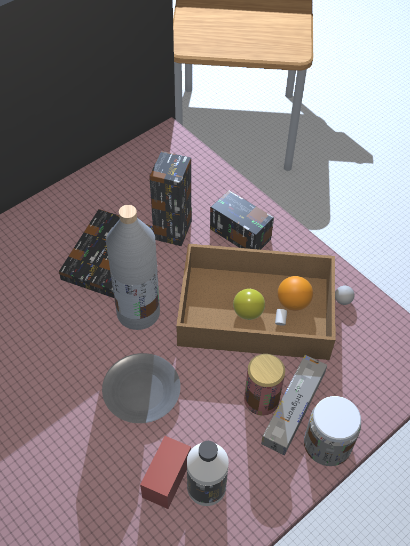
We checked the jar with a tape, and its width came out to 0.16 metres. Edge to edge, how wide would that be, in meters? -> 0.16 metres.
